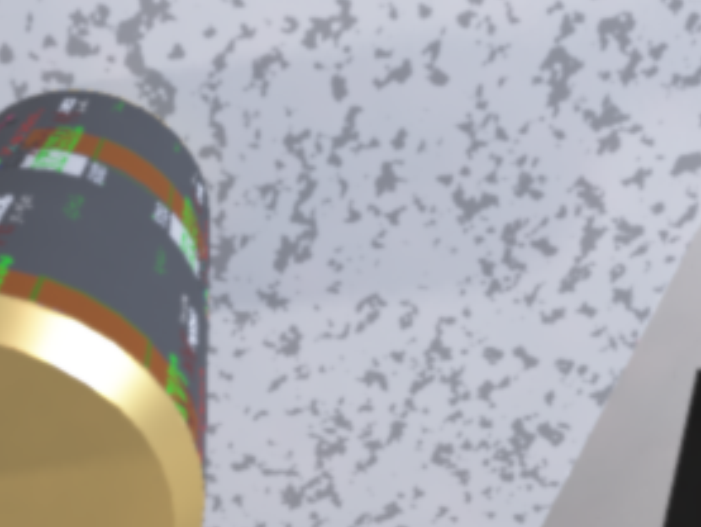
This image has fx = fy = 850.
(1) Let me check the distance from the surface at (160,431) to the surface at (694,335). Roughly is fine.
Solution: Approx. 1.03 m.
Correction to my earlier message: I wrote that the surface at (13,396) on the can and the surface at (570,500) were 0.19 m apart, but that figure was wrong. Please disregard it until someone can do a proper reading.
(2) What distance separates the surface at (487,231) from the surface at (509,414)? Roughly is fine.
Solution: Approx. 0.06 m.
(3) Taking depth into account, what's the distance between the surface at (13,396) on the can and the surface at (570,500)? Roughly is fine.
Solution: Approx. 1.1 m.
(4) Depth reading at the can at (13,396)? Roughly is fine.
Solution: Approx. 0.1 m.
